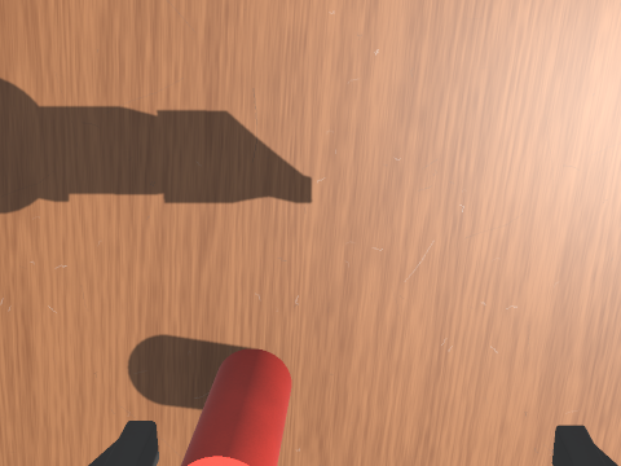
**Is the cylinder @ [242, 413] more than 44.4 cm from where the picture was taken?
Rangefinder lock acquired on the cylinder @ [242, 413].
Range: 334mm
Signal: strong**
no

